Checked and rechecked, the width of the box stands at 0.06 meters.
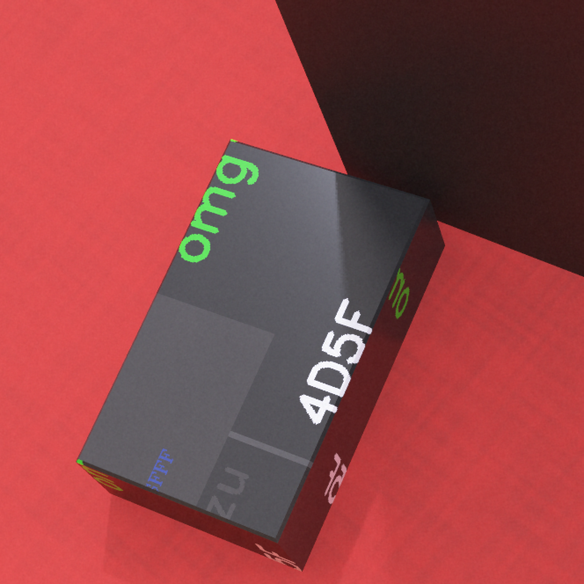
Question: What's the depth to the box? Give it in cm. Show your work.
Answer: Real size = 6.0 cm (given)
Endpoints: (155, 296), (379, 394)
Size in the image = sqrt((379 - 155)^2 + (394 - 296)^2) = 244 px
Focal length: about 1750 px
Distance from the camera = focal length * real size / size in the image = 1750 * 6.0 / 244 = 43.0 cm
